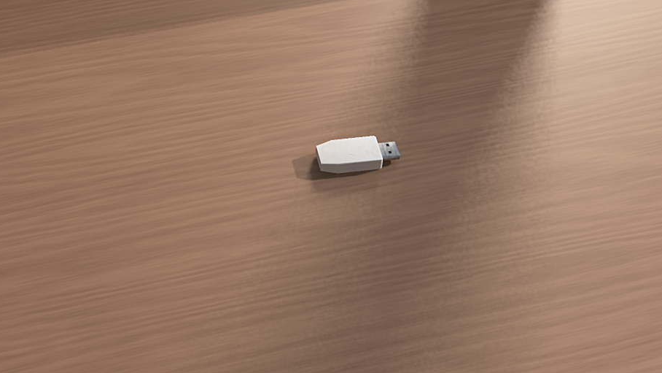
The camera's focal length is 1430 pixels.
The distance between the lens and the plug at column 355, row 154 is 514 mm.
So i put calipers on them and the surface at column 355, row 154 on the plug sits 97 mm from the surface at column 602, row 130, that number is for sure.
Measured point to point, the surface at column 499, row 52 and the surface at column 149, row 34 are 138 mm apart.
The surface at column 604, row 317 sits 479 mm from the camera.
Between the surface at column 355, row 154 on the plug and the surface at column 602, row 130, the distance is 97 mm.
